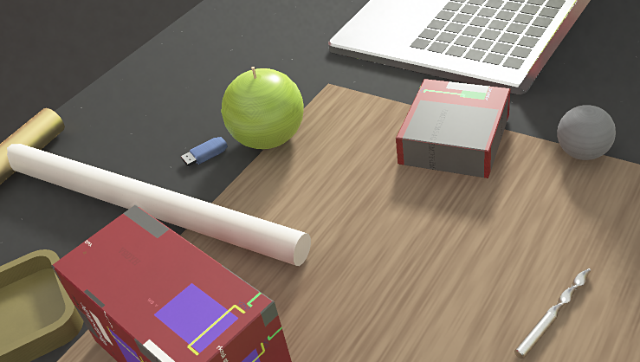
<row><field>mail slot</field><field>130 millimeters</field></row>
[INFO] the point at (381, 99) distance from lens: 663 millimeters
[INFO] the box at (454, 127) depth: 573 millimeters
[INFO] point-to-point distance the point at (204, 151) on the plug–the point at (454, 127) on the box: 217 millimeters
